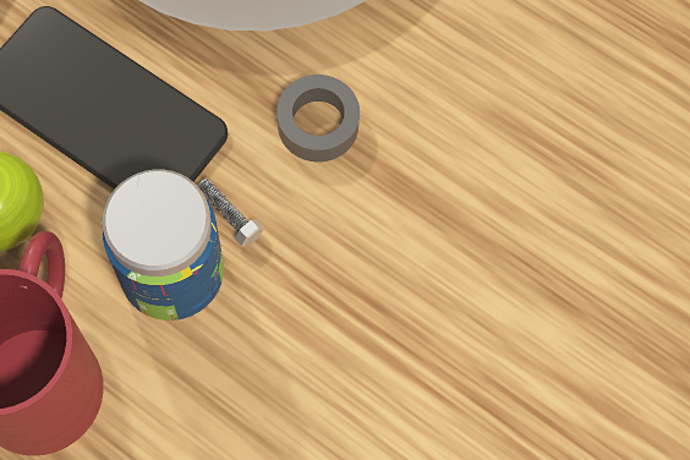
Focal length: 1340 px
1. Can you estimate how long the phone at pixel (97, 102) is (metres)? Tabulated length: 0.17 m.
0.17 m
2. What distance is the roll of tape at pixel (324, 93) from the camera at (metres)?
0.919 m
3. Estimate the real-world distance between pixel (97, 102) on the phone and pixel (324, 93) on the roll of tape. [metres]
0.157 m
